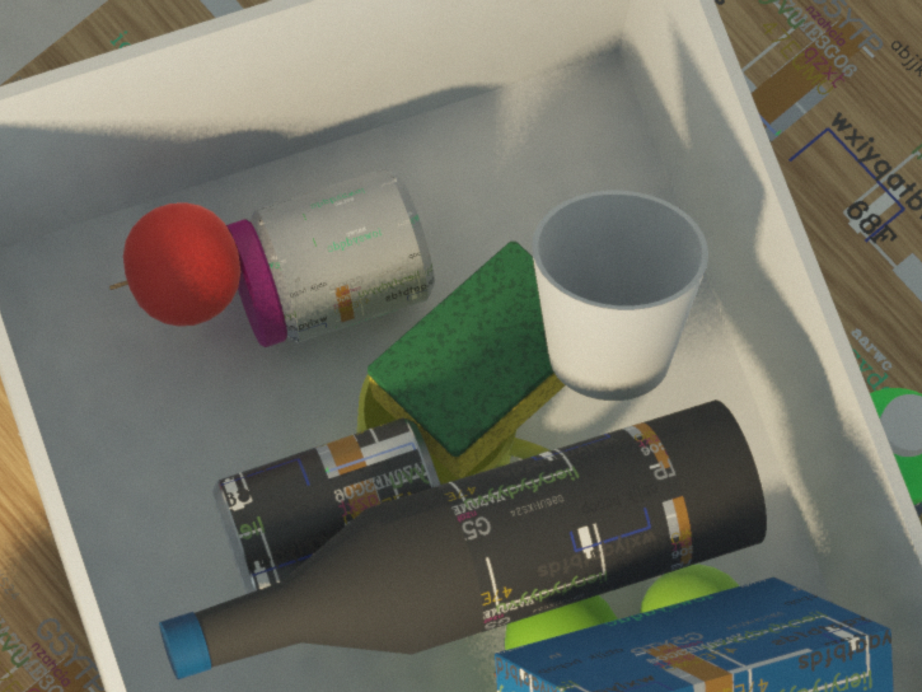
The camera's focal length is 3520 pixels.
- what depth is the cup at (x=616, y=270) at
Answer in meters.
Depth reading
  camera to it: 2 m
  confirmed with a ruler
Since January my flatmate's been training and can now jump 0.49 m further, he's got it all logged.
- 2 m.
